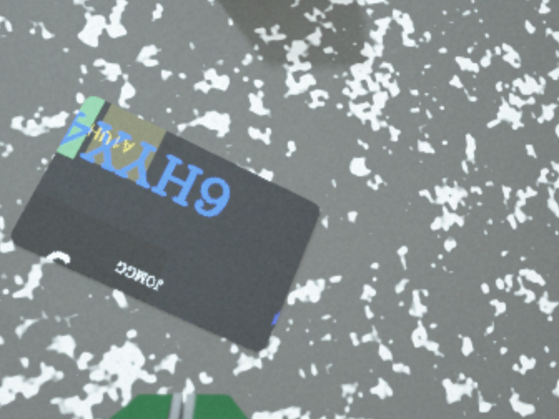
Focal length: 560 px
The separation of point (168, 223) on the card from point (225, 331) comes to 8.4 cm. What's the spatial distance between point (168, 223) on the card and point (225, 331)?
8.4 cm
